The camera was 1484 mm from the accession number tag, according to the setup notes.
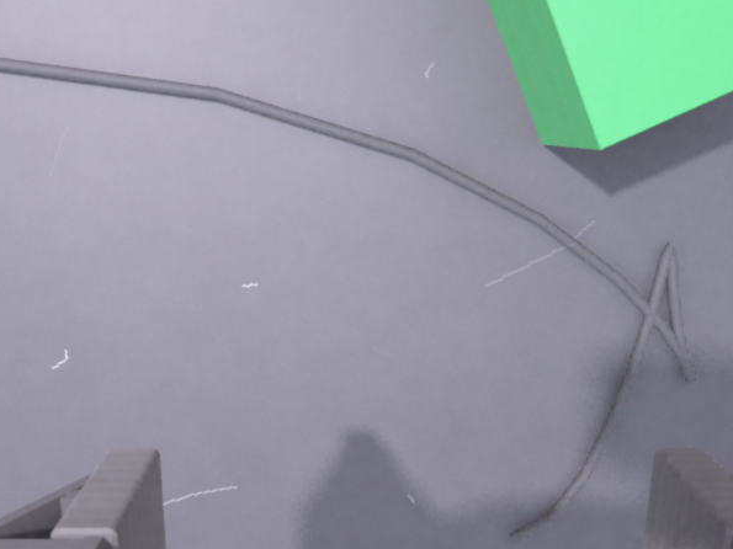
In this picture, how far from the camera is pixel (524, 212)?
190 mm

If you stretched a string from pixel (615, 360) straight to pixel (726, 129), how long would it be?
72 mm

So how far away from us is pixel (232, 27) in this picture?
179 mm

